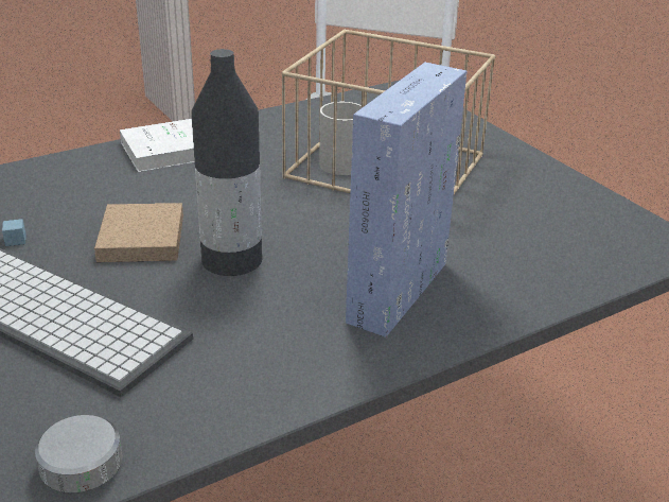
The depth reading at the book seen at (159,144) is 1508 mm.
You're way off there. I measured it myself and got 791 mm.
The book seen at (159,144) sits 791 mm from the camera.
